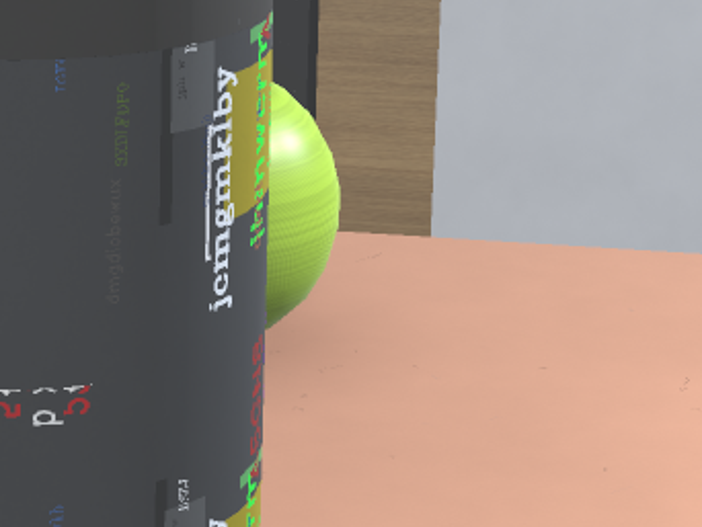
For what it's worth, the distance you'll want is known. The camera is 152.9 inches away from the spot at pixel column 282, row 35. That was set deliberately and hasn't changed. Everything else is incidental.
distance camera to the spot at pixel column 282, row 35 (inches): 152.9
